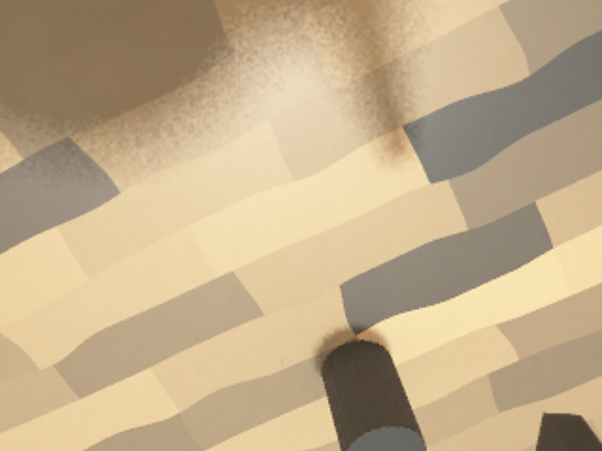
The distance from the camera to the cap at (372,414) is 17.3 cm.
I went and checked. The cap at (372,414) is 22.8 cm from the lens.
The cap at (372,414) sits 22.8 cm from the camera.
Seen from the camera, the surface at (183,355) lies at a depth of 24.9 cm.
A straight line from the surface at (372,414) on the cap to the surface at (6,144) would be 14.3 cm long.
